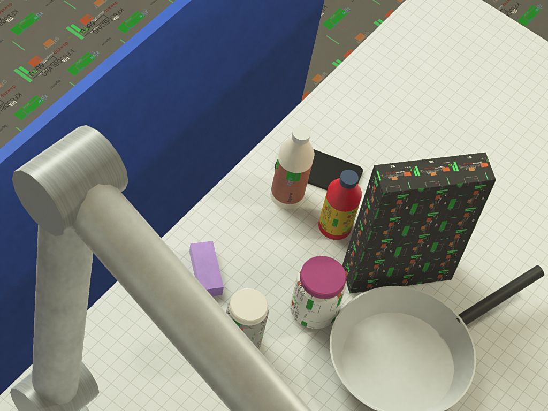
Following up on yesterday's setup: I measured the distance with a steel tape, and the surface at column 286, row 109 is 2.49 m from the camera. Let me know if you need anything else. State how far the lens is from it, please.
The camera is separated from the surface at column 286, row 109 by 2.49 m.
